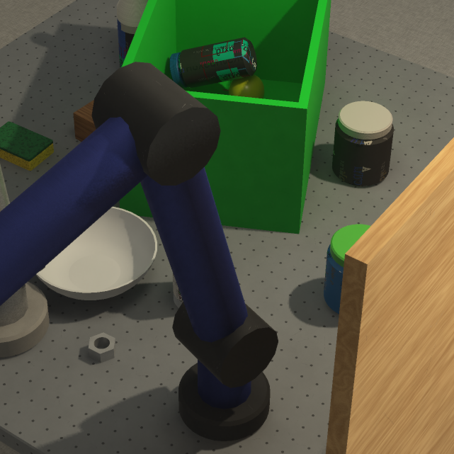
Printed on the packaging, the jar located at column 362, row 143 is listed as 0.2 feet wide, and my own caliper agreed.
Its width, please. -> 0.2 feet
